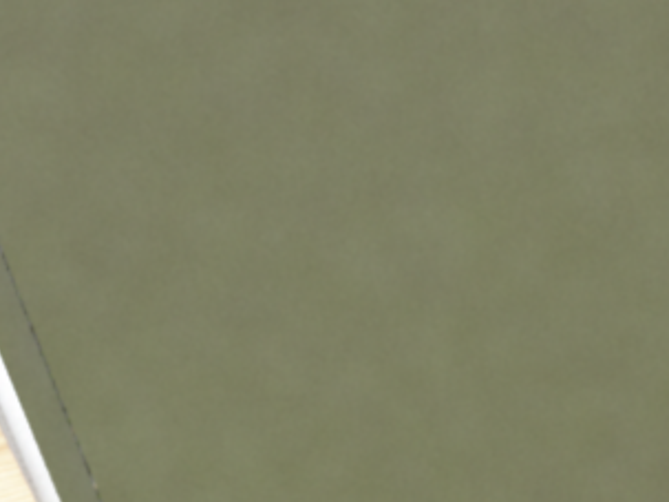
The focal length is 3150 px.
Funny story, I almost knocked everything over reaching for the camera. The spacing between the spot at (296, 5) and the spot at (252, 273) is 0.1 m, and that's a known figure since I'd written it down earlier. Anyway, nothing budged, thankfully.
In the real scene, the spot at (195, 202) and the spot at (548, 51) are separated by 0.11 m, point to point.
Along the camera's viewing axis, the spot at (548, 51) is 0.92 m out.
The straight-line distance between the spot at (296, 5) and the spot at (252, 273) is 0.1 m.
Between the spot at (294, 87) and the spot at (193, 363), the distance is 0.11 m.
